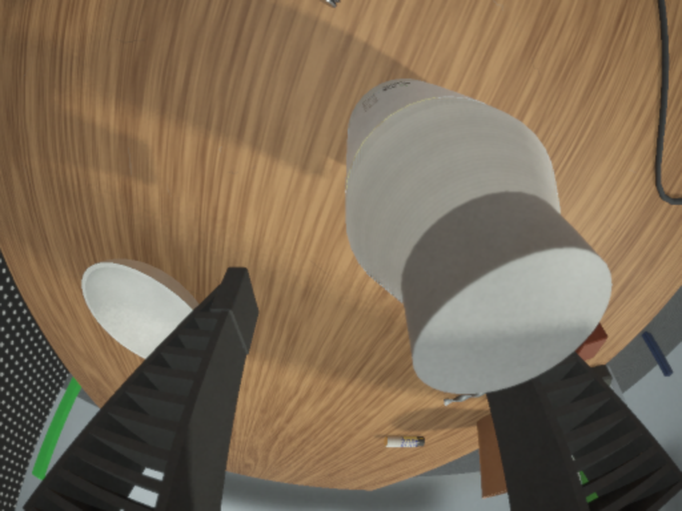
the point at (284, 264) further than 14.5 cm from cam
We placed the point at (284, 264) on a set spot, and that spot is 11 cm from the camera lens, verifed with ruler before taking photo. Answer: no
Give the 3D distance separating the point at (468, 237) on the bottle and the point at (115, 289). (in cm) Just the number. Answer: 15.4
